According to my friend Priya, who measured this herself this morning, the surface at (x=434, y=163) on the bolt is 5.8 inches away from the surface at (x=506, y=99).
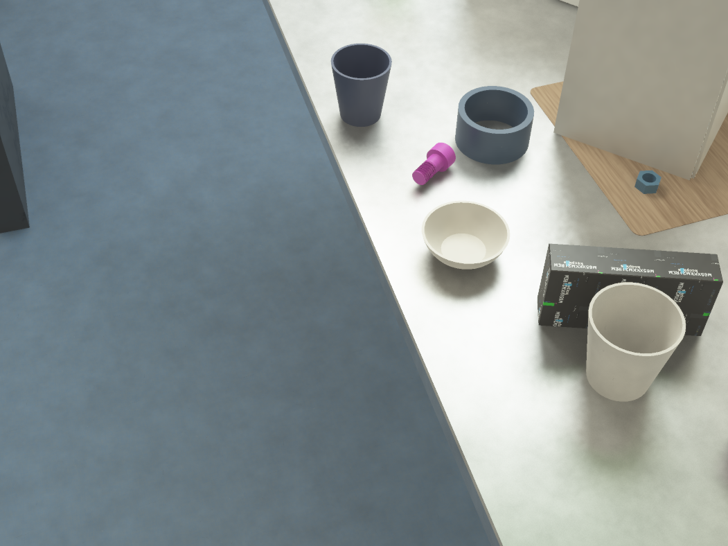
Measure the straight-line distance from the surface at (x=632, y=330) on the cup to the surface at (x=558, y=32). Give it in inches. 23.2 inches
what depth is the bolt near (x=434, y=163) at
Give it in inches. 49.3 inches
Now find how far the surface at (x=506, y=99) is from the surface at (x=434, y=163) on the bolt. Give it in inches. 5.8 inches
